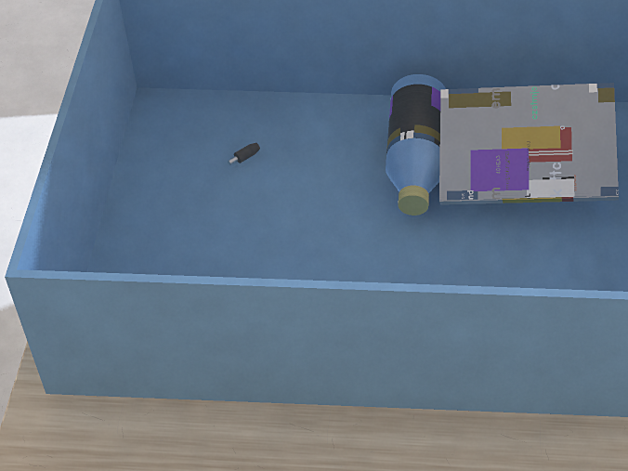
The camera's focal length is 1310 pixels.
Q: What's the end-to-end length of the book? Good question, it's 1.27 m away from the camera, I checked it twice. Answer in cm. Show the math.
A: Depth = 127.0 cm, as given
Edge pixels: (440, 146), (616, 141)
Apparent span = sqrt((616 - 440)**2 + (146 - 141)**2) = 176 px
Real span = depth * apparent span / focal length = 127.0 * 176 / 1310 = 17.1 cm
